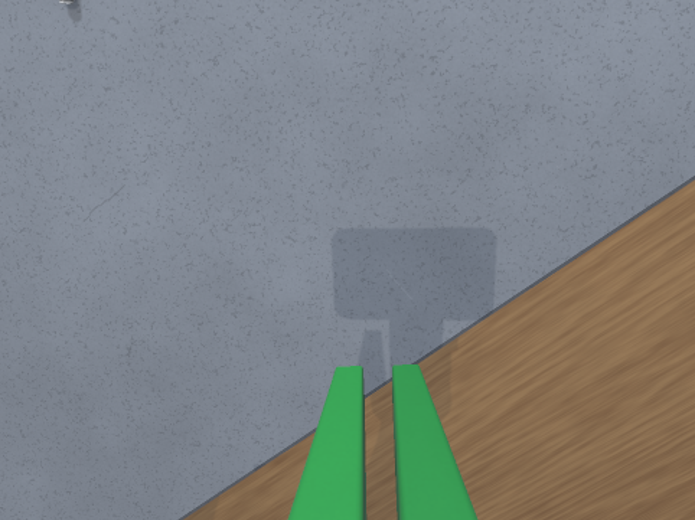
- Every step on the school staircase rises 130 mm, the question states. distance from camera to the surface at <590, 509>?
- Roughly 1316 mm from the viewpoint.
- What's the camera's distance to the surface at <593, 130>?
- 214 mm.
